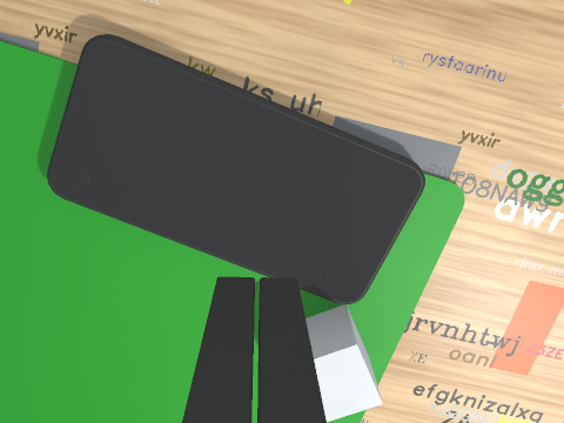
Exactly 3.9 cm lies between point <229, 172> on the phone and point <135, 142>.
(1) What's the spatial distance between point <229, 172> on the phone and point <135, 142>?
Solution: 3.9 cm.
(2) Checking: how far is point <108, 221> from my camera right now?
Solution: 23.4 cm.
